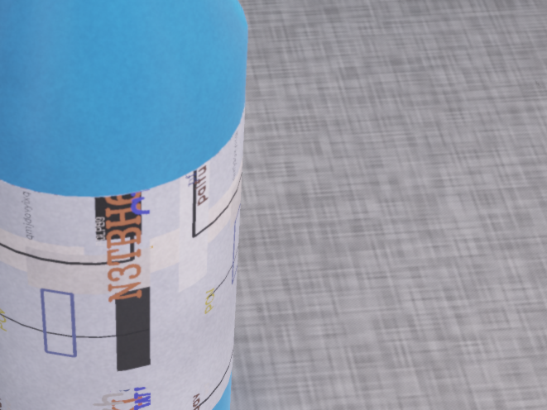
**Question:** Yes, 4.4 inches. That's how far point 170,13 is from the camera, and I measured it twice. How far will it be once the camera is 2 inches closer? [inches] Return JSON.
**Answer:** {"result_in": 2.4}

